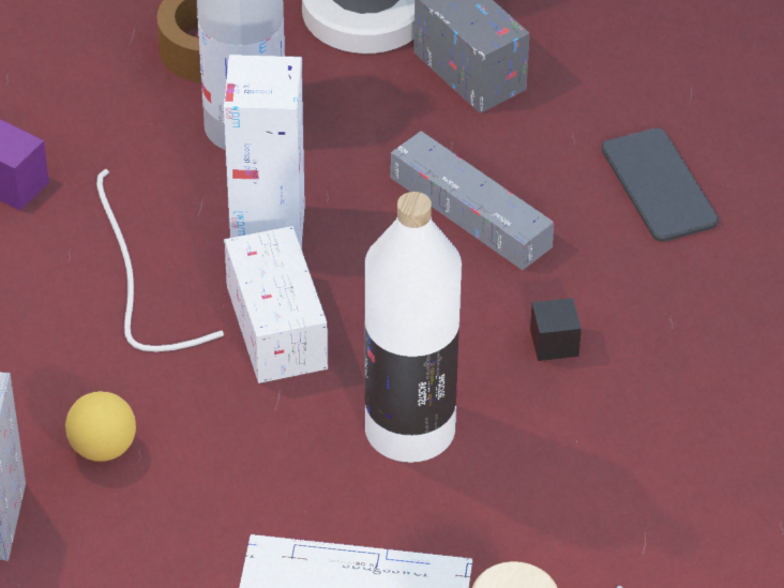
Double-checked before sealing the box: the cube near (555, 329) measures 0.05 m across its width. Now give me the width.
0.05 m

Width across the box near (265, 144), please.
0.08 m

